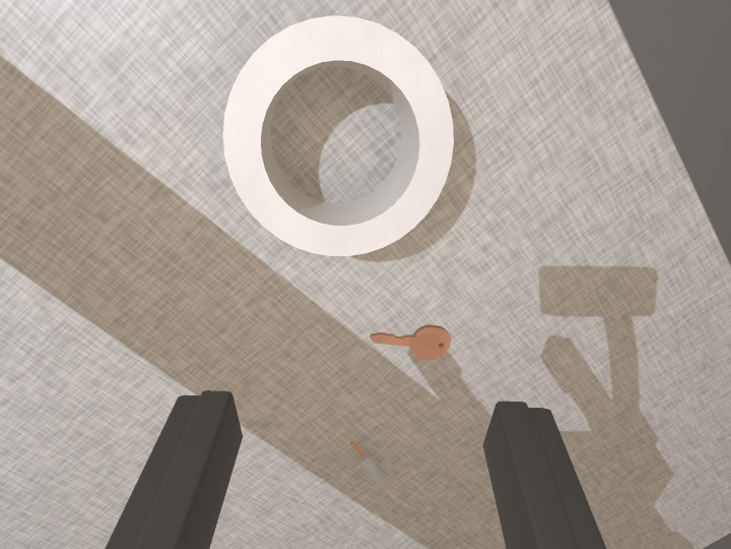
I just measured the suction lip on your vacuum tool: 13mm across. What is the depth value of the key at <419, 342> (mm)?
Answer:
303mm
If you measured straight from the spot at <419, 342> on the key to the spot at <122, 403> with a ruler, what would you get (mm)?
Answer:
218mm
